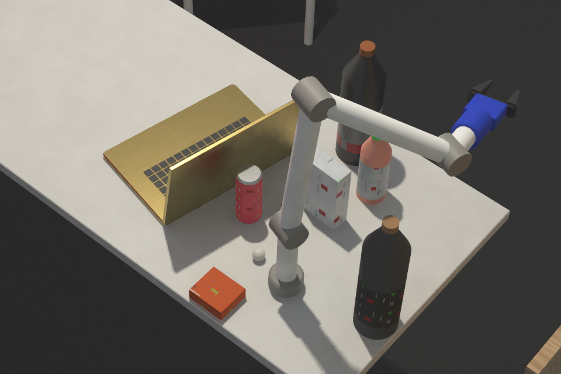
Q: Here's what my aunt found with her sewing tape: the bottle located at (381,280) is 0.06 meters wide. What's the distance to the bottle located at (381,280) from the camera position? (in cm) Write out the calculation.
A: Physical span ≈ 6.0 cm (your figure)
Edges: (358, 273), (405, 281)
Span in pixels = √((405 − 358)² + (281 − 273)²) = 48 px
Focal length ≈ 1280 px
Depth = focal length × physical span ÷ span in pixels = 1280 × 6.0 ÷ 48 = 160.0 cm
